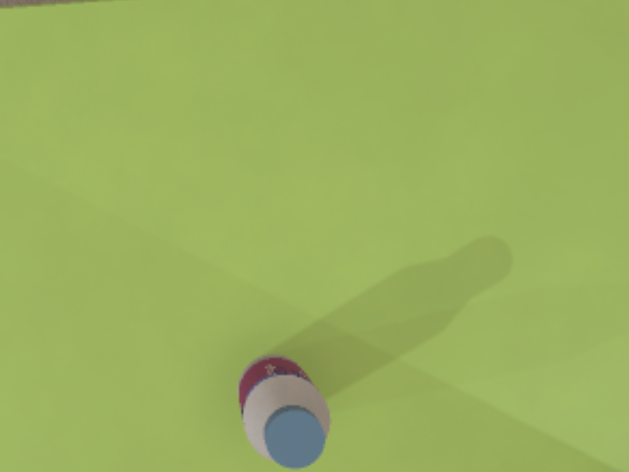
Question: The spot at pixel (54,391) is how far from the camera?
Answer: about 20.2 in

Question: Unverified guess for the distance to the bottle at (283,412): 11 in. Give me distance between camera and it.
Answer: about 15.7 in

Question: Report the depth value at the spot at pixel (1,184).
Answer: about 20.1 in

